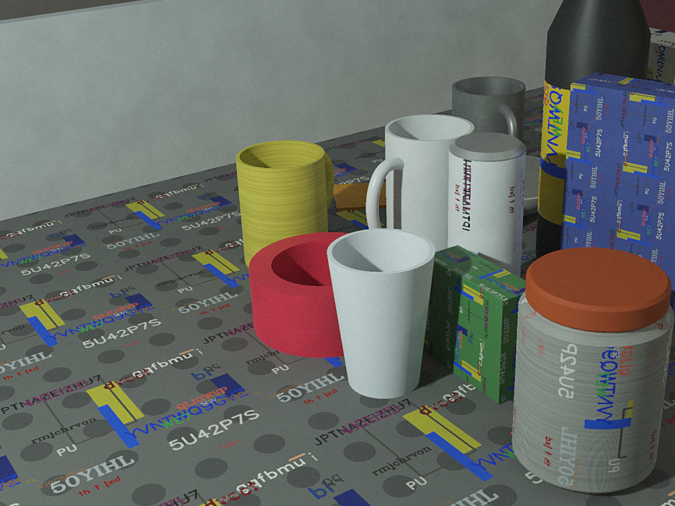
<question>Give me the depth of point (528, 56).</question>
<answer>approximately 1.375 m</answer>
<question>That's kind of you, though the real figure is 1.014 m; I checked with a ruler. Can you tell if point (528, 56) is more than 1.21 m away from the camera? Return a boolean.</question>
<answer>false</answer>
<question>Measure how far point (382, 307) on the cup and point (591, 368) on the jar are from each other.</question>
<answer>approximately 0.104 m</answer>
